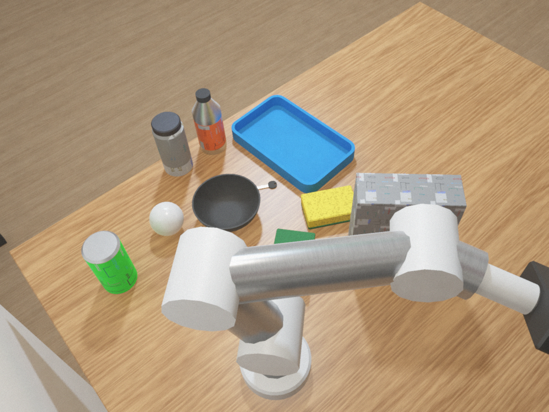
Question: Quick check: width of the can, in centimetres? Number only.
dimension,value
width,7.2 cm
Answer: 7.2

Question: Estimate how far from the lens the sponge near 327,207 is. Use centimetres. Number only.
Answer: 114.4

